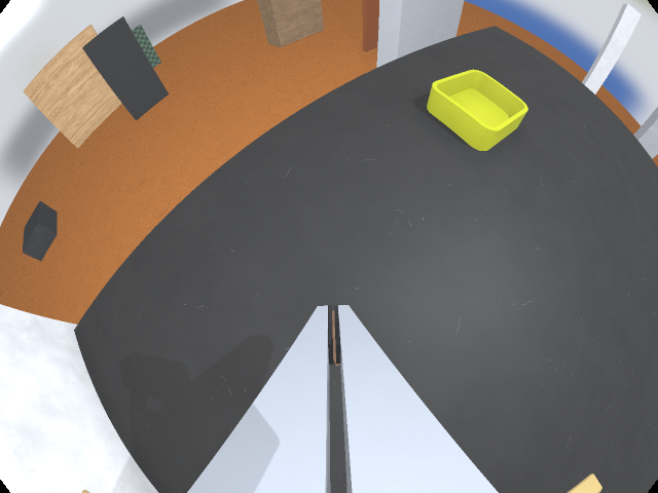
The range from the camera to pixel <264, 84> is 133.2 centimetres.
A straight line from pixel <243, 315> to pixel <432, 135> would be 29.2 centimetres long.
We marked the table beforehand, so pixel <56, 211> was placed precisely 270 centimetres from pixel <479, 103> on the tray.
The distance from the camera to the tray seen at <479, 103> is 28.6 centimetres.
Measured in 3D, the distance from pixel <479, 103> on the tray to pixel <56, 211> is 270 centimetres.
